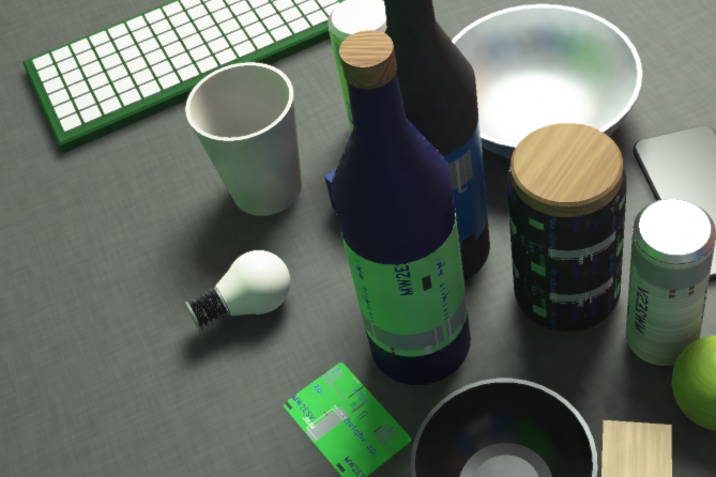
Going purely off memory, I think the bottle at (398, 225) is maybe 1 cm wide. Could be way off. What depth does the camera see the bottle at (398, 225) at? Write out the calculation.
Real span ≈ 7.3 cm
Opposite edges: (337, 214), (453, 200)
Span in pixels = √((453 − 337)² + (214 − 200)²) = 117 px
Focal length ≈ 1120 px
Depth = focal length × real span ÷ span in pixels = 1120 × 7.3 ÷ 117 = 69.9 cm
